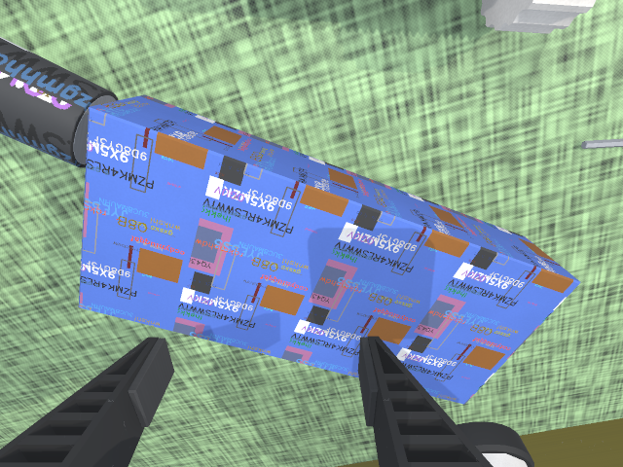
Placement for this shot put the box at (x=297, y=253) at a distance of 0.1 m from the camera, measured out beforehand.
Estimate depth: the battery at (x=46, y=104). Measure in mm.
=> 87 millimeters
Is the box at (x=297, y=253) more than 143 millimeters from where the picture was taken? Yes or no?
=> no
